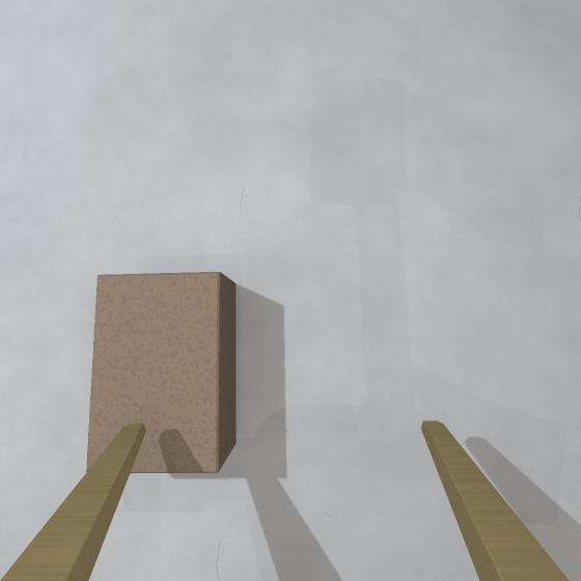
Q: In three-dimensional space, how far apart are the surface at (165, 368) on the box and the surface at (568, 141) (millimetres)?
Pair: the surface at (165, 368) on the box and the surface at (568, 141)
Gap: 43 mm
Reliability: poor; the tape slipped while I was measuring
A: 224
